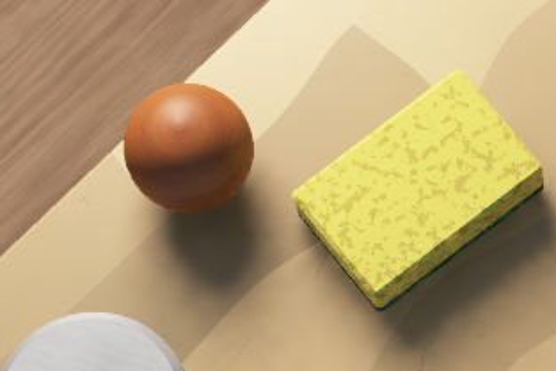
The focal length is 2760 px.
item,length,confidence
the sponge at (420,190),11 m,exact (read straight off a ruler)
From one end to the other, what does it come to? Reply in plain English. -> That 11 m doesn't fit this picture. I'd estimate 0.1 m.
